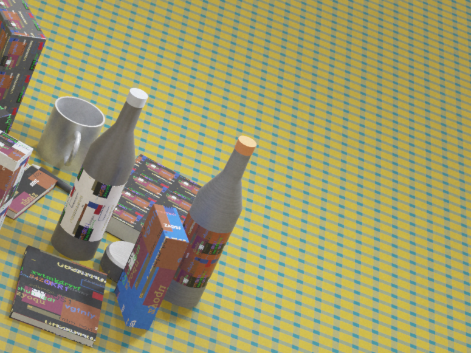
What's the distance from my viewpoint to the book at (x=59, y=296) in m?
3.72
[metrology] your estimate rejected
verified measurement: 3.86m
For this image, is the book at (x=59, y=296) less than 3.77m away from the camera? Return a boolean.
False
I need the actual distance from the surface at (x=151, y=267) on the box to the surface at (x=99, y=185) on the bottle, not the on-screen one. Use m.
0.18
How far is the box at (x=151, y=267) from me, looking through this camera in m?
3.83
